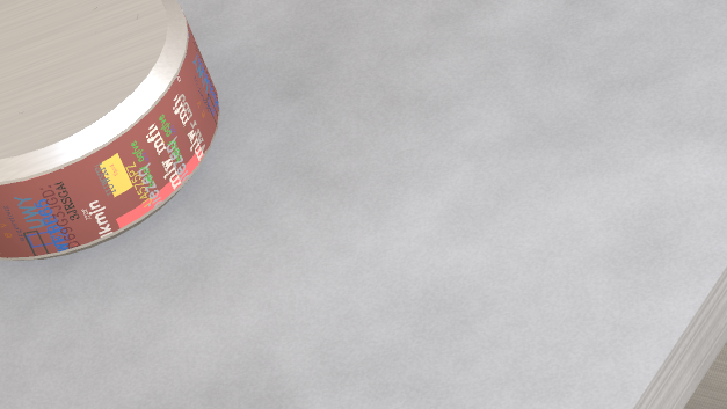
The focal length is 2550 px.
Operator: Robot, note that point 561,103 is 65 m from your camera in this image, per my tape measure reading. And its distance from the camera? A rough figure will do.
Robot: Roughly 65 cm. The 65 m figure must have the wrong number or unit.
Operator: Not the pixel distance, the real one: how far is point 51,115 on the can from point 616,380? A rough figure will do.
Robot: 17 cm
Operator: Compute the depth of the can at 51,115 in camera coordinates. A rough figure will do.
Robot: 65 cm
